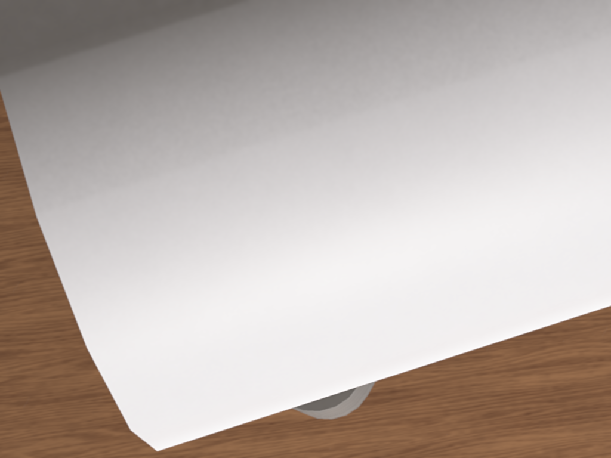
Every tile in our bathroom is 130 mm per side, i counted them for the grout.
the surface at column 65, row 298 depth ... 1629 mm
